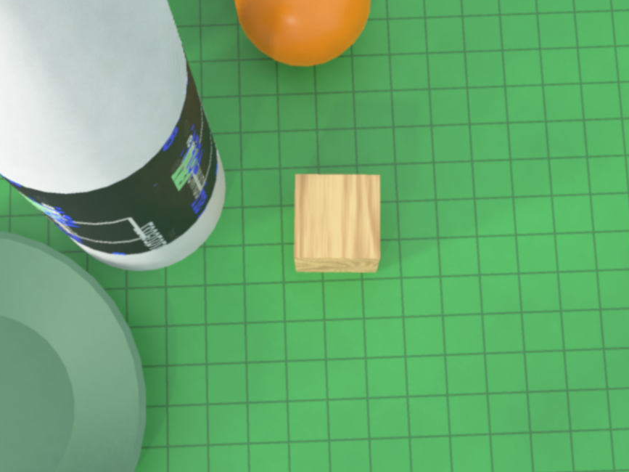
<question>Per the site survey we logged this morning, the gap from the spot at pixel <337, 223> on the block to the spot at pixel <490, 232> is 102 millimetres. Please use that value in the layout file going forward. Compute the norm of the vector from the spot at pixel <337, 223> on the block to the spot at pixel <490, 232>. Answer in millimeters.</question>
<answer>102 millimetres</answer>
